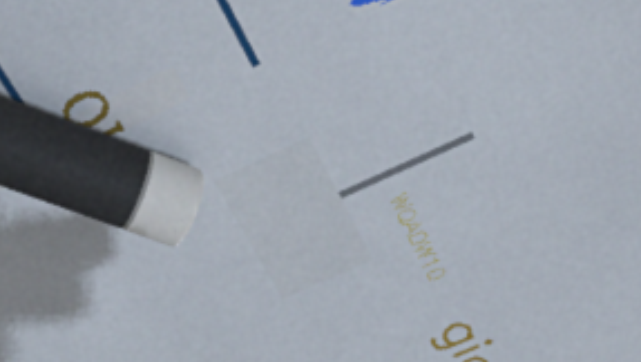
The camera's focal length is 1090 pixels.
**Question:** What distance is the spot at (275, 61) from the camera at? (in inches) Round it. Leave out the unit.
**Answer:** 10

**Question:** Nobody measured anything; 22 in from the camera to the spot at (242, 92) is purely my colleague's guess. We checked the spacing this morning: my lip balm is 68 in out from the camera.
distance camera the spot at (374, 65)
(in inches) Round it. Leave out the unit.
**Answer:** 10

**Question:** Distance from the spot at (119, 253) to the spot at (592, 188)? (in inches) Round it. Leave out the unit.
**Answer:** 4

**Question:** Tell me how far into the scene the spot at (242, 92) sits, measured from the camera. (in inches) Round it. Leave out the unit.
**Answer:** 10

